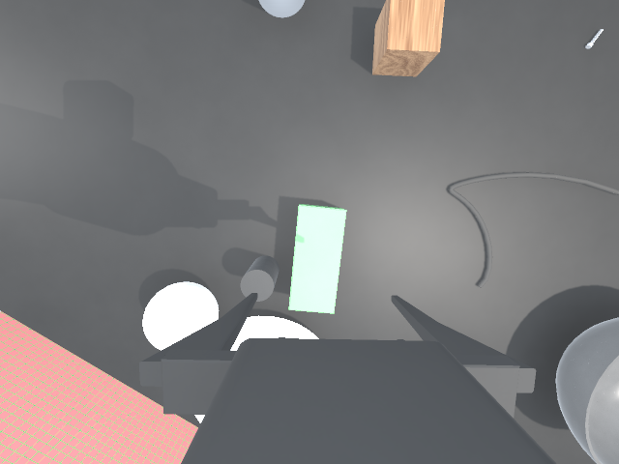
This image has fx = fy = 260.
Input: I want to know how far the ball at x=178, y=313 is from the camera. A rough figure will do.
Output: Roughly 22 centimeters
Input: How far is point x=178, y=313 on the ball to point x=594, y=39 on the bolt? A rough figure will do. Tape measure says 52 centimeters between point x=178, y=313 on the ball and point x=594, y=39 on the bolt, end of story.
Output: 52 centimeters
